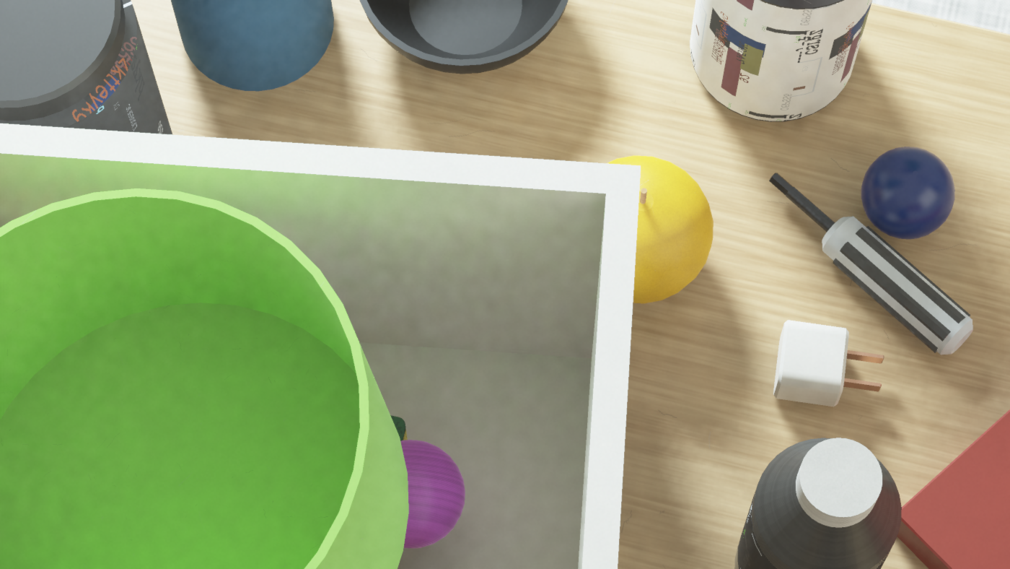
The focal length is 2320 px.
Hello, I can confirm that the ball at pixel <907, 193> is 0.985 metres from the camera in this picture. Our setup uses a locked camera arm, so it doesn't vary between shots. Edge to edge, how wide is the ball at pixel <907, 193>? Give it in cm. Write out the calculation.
Distance from the camera = 98.5 cm (from the question)
Edge pixels: (874, 225), (940, 159)
Size in pixels = sqrt((940 - 874)^2 + (225 - 159)^2) = 93 px
Actual size = distance from the camera * size in pixels / focal length = 98.5 * 93 / 2320 = 3.9 cm
